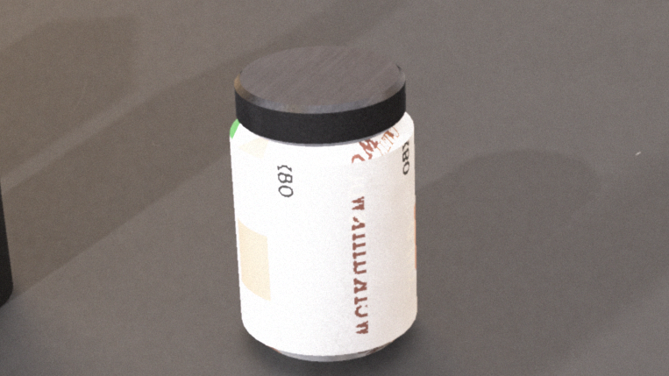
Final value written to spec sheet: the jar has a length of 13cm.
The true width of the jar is 7cm.
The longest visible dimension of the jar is 13cm.
